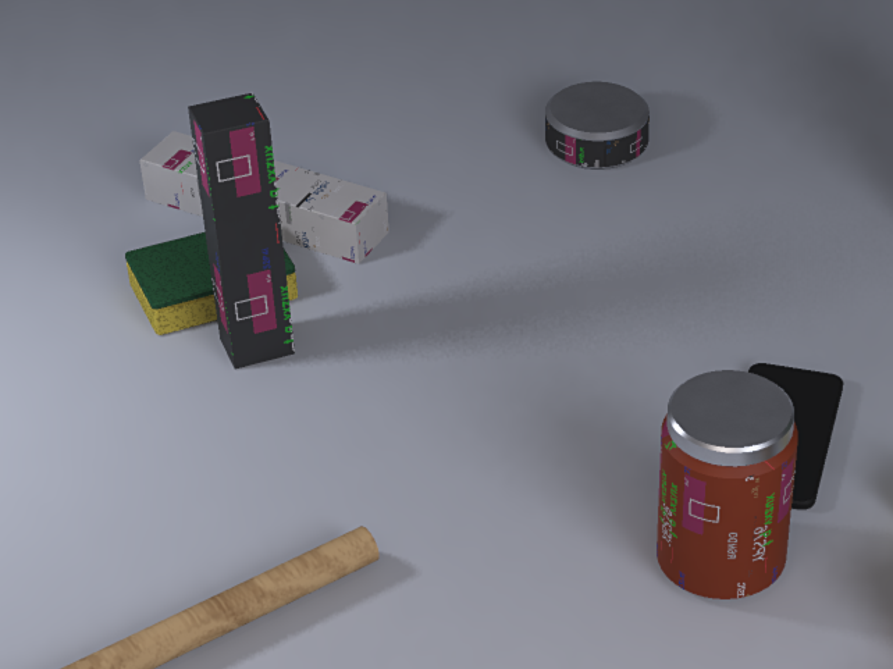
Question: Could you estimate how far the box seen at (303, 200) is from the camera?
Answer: Approx. 1.64 meters.

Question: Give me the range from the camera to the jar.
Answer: Approx. 1.31 meters.

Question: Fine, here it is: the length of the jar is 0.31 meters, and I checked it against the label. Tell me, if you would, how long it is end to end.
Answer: 0.31 meters.

